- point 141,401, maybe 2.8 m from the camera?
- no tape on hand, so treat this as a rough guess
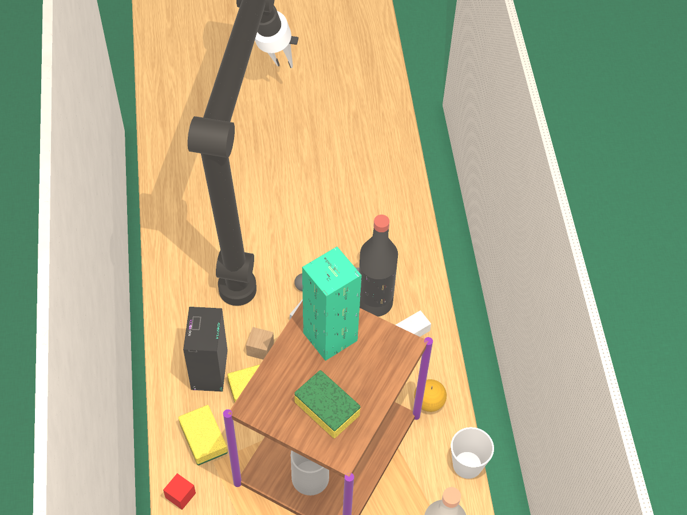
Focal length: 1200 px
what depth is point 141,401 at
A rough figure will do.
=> approximately 3.3 m
